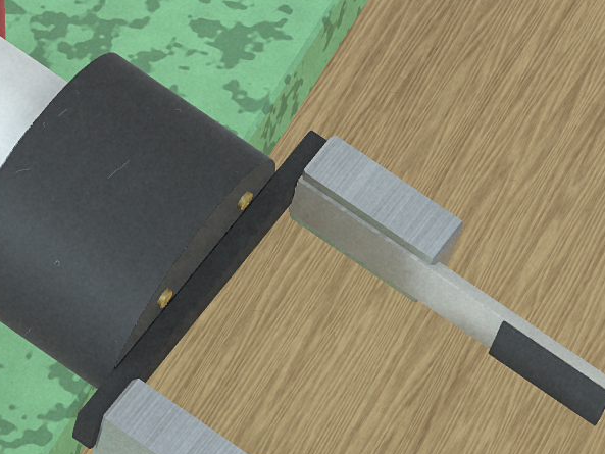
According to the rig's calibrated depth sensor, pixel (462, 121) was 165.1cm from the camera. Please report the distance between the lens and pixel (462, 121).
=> The camera is 165.1cm from pixel (462, 121).
